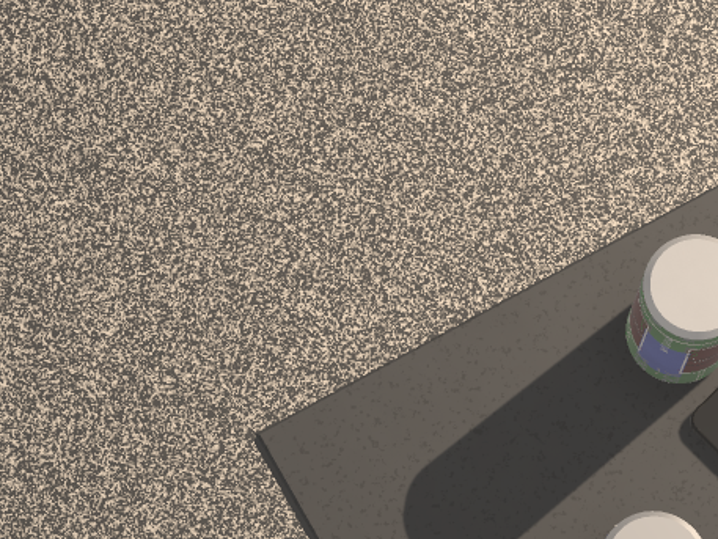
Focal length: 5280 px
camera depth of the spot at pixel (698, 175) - 4.3 m.
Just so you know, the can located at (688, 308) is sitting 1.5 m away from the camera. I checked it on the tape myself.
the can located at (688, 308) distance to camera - 1.5 m.
